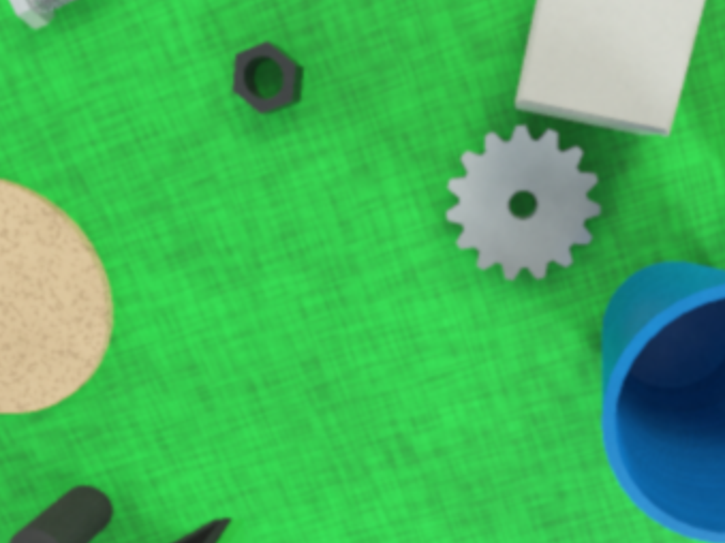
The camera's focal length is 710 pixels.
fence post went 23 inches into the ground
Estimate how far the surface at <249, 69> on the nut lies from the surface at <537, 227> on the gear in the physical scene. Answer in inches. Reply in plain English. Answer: I get 4.1 inches.
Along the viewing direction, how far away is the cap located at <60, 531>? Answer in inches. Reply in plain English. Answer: 10.4 inches, roughly.
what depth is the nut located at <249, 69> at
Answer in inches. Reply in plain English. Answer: 9.5 inches, roughly.
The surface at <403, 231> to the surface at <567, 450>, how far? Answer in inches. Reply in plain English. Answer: My estimate is 3.9 inches.
